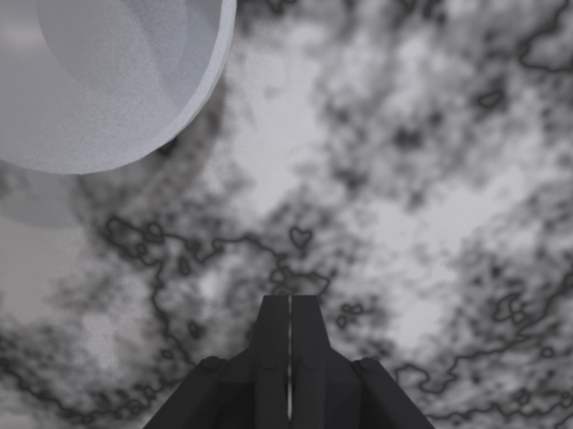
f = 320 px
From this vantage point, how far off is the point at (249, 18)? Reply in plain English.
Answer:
Approximately 0.122 meters.
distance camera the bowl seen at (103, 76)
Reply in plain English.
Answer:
0.126 meters.
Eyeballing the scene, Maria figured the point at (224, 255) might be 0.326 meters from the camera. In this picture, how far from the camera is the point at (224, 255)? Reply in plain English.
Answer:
That's 0.15 meters.
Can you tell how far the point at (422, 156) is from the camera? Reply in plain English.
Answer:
0.134 meters.
